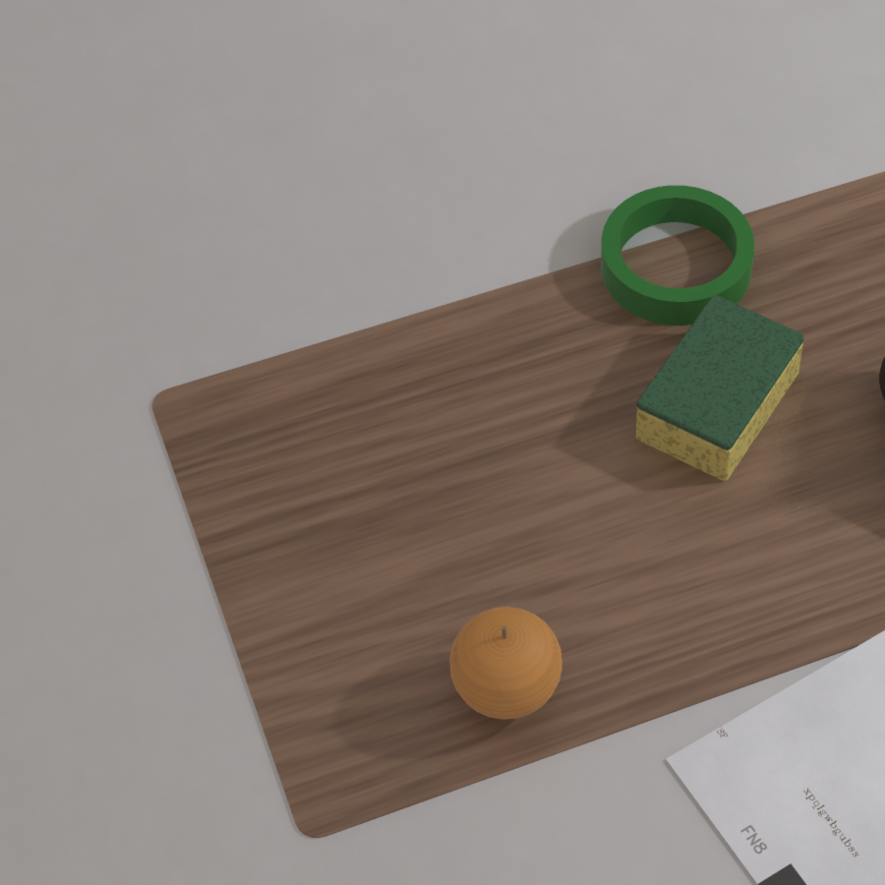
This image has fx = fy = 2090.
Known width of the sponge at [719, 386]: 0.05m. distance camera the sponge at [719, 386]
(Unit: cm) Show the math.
Real size ≈ 5.0 cm (your figure)
Edge pixels: (670, 353), (767, 418)
Size in pixels = √((767 − 670)² + (418 − 353)²) = 117 px
Distance = focal length × real size ÷ size in pixels = 2090 × 5.0 ÷ 117 = 89.3 cm
